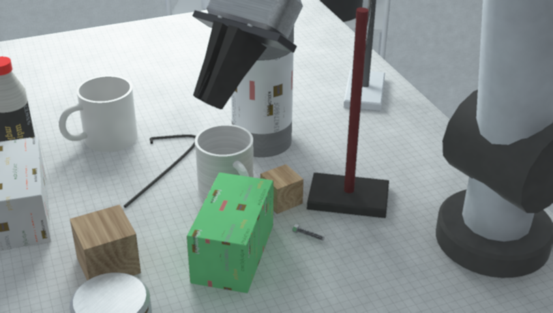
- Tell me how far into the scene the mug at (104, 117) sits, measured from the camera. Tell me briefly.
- It's 1088 mm away.
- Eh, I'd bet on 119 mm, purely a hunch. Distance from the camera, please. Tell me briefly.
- Somewhere near 1088 mm.
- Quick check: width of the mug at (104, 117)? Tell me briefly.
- Approximately 102 mm.
